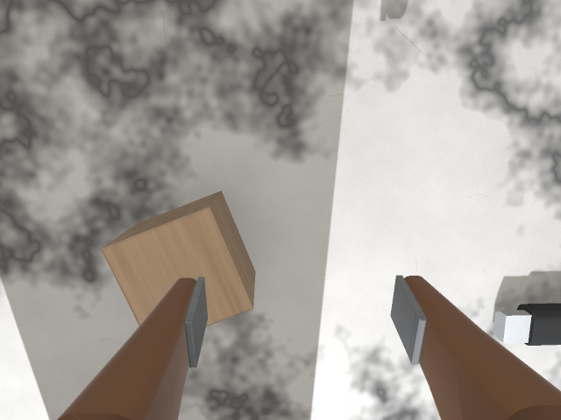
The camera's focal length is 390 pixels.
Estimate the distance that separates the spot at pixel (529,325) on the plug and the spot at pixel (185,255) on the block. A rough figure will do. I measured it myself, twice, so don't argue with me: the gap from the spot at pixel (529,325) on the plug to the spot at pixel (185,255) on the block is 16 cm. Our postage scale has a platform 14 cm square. 16 cm
